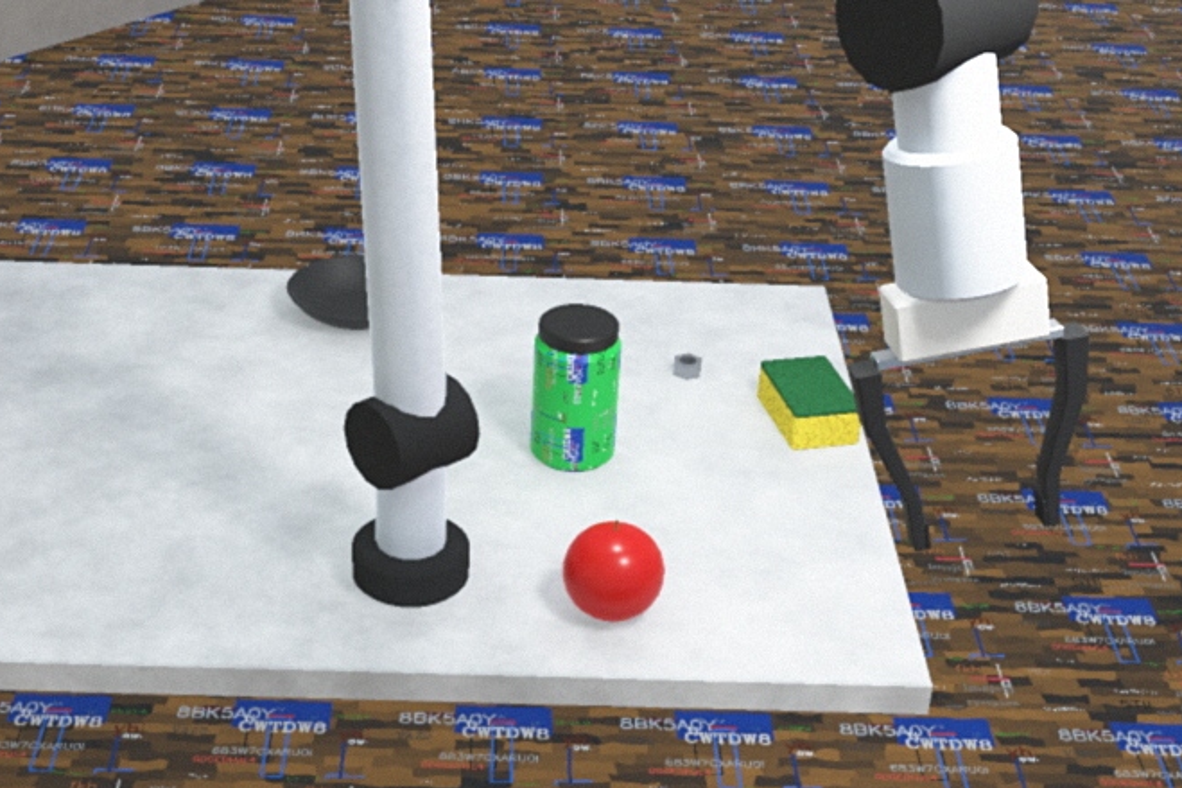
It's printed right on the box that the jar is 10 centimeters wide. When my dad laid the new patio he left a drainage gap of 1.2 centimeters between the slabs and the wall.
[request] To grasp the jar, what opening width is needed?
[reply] 10 centimeters.
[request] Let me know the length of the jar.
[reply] About 20 centimeters.
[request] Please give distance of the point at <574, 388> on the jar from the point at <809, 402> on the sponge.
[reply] About 32 centimeters.
